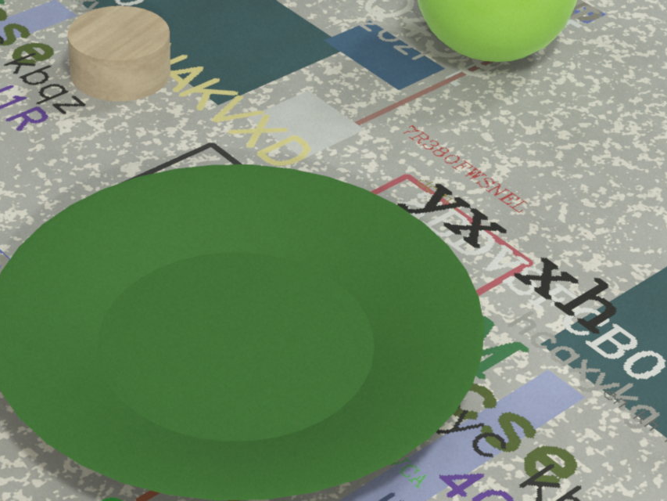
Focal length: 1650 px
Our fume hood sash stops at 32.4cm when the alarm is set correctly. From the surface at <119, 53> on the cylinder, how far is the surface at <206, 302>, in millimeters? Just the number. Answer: 142
